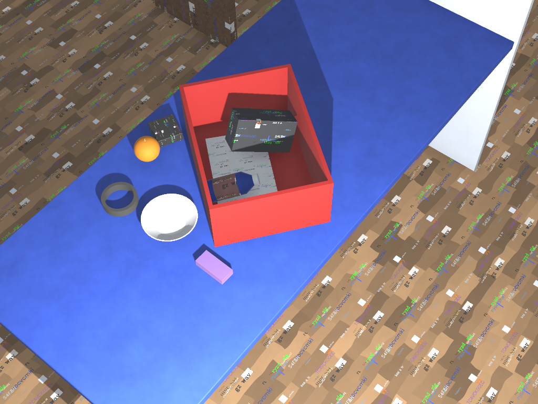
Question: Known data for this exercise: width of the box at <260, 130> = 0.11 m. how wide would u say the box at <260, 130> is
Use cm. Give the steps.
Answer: Real span ~ 11.0 cm (your figure)
Answer: 11.0 cm
